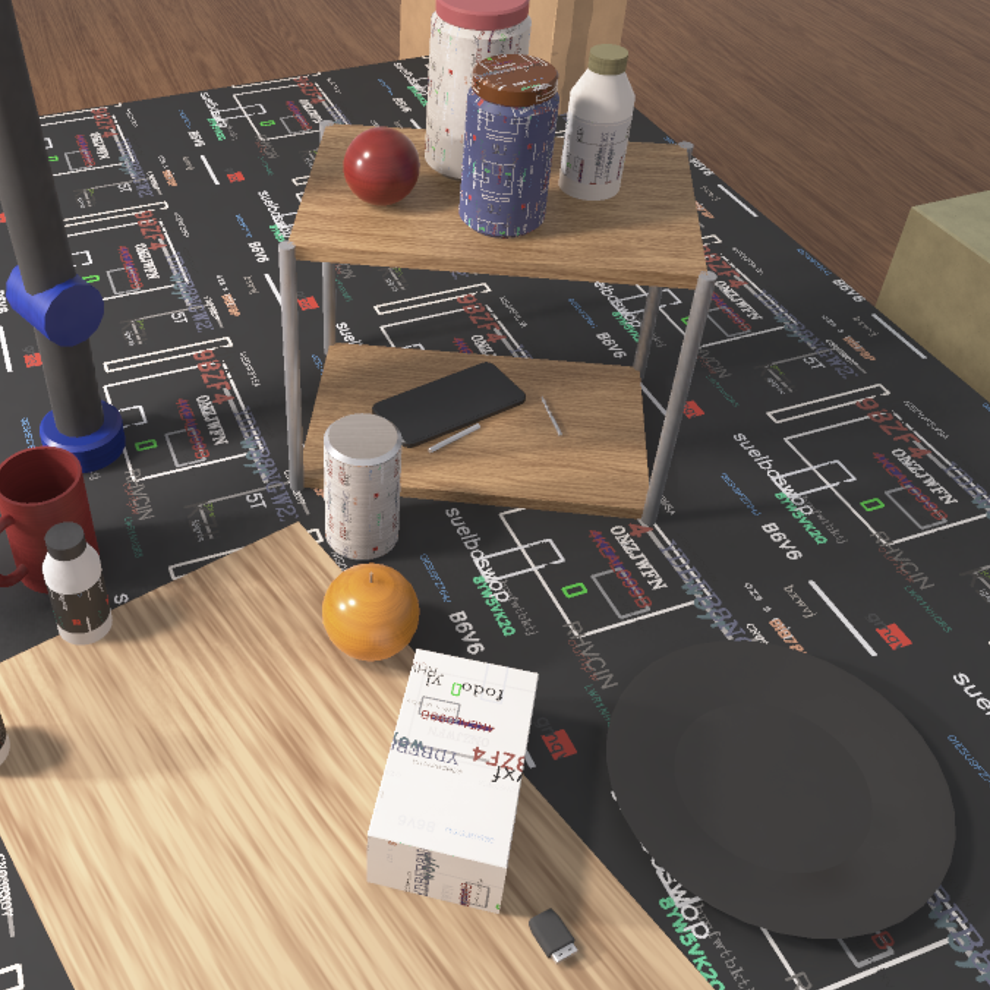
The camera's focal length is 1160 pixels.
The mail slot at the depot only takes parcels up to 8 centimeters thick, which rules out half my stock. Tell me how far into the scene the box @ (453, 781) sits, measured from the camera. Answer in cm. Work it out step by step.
Physical span ≈ 16.7 cm
Edges: (429, 895), (475, 661)
Span in the image = √((475 − 429)² + (895 − 661)²) = 238 px
Depth = focal length × physical span / span in the image = 1160 × 16.7 / 238 = 81.4 cm
